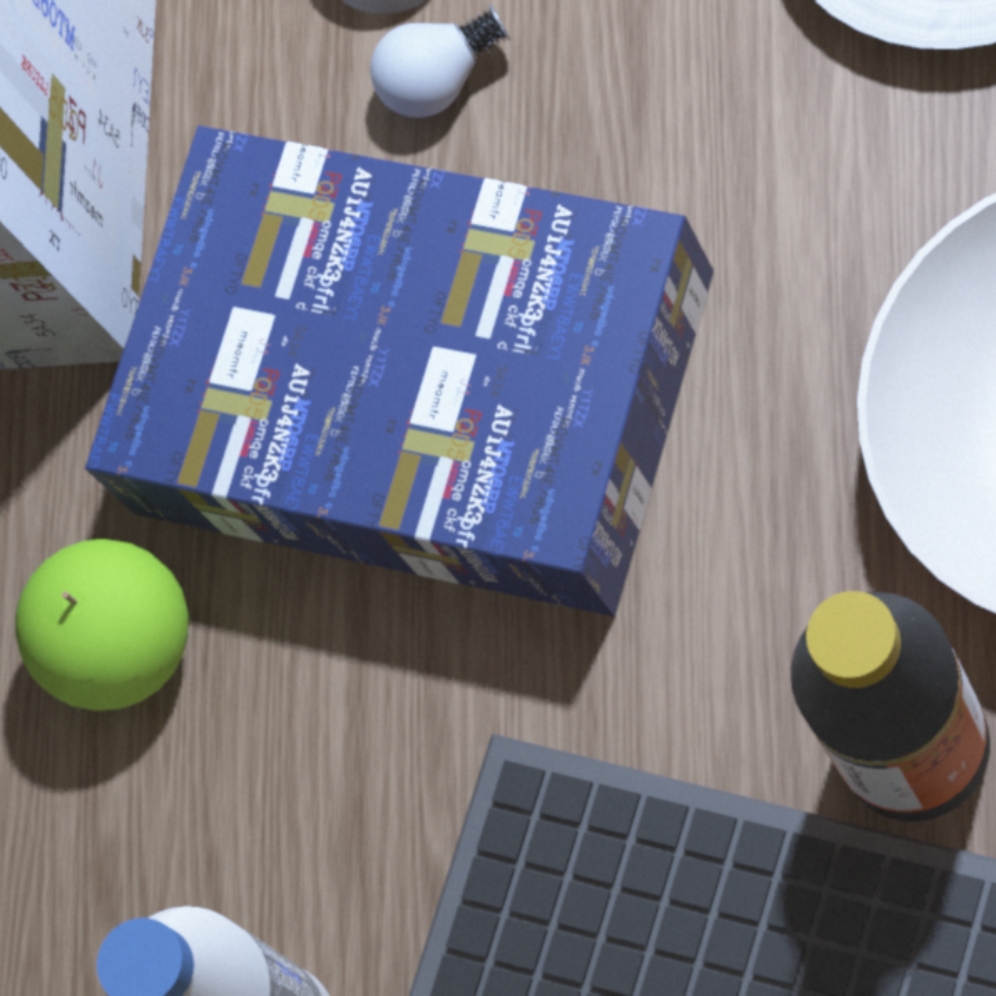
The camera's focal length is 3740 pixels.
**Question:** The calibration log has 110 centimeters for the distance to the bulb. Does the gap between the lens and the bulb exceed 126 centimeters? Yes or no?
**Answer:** no

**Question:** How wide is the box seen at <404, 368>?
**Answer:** approx. 16 centimeters

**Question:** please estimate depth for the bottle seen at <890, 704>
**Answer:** approx. 95 centimeters

